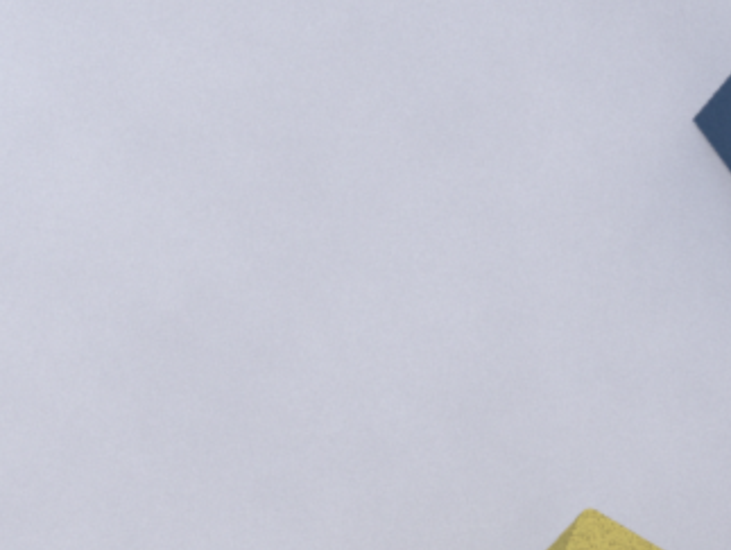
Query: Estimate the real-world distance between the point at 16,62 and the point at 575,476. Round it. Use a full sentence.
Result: The straight-line distance between the point at 16,62 and the point at 575,476 is 0.19 metres.
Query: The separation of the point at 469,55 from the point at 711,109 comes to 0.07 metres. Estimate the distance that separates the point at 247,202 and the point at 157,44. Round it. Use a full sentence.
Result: The distance from the point at 247,202 to the point at 157,44 is 0.05 metres.
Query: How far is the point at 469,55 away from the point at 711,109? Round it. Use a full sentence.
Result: As the crow flies, the point at 469,55 to the point at 711,109 is 0.07 metres.
